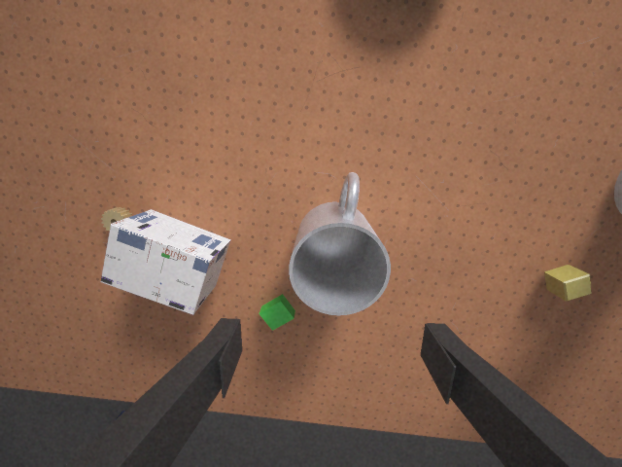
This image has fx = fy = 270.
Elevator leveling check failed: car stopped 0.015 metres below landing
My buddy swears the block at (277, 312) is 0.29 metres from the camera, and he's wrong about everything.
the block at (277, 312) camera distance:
0.319 metres
